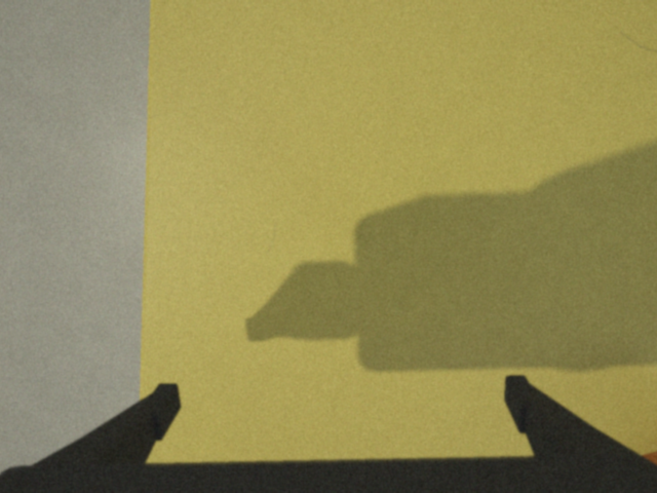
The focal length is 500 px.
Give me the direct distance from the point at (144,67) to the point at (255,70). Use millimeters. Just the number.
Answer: 747
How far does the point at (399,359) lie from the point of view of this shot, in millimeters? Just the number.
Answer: 187
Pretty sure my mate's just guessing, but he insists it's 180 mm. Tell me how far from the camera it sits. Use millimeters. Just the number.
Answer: 187
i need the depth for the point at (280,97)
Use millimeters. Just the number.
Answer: 163
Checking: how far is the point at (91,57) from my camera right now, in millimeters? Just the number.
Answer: 819
